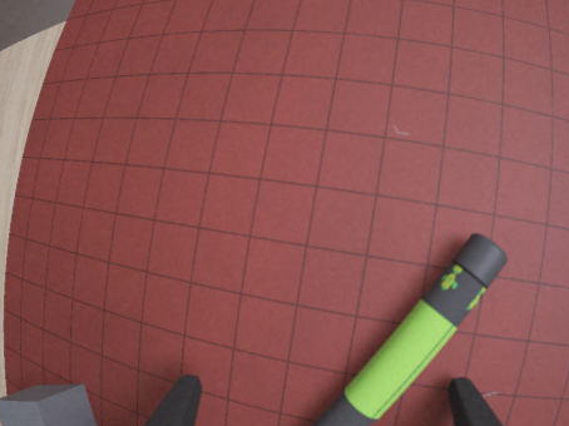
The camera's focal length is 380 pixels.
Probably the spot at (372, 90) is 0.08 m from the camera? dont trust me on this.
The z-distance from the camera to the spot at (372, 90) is 0.12 m.
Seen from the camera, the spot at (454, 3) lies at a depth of 0.12 m.
